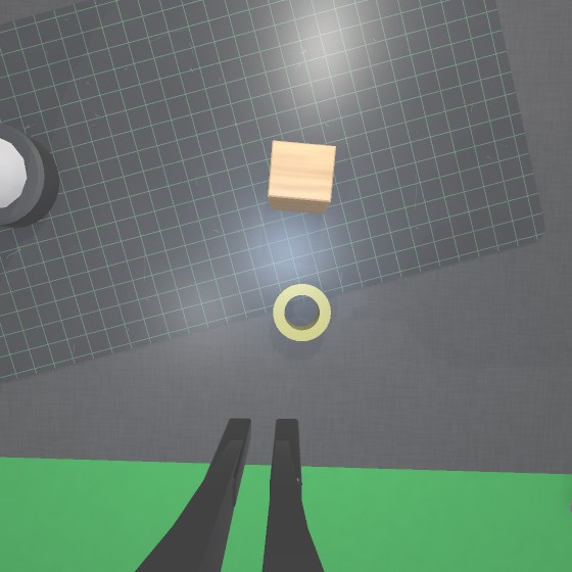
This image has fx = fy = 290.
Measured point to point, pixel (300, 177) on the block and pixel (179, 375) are 21.6 cm apart.
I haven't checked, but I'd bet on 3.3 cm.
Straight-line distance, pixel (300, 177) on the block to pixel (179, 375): 21.6 cm.
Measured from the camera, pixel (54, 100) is 26.9 cm away.
